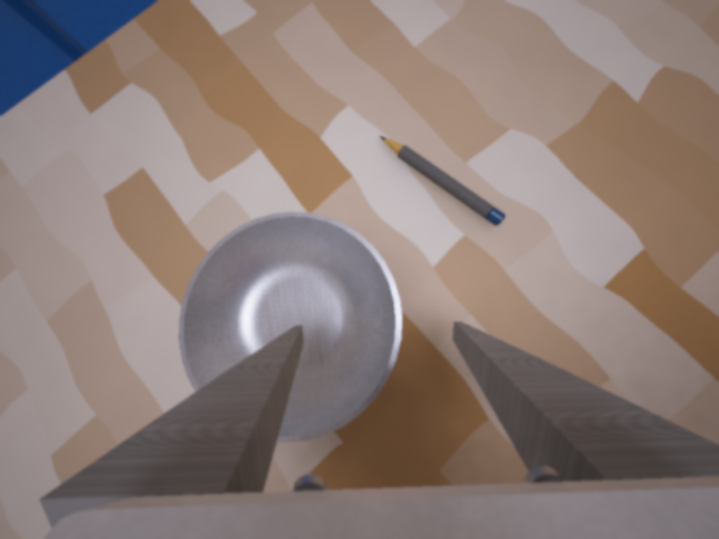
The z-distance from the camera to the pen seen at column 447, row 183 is 7.3 in.
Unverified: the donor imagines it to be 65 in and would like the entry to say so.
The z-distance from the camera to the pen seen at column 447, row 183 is 7.3 in.
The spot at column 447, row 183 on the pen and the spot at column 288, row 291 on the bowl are 5 in apart.
